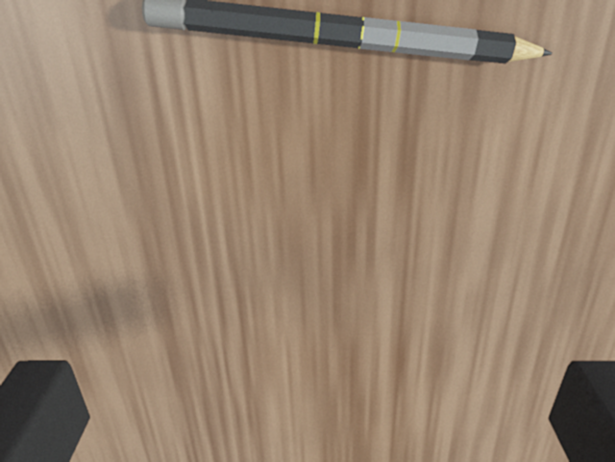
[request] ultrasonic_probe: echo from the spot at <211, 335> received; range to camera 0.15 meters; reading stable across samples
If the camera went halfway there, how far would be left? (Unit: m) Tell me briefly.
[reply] That would be 0.075 meters.
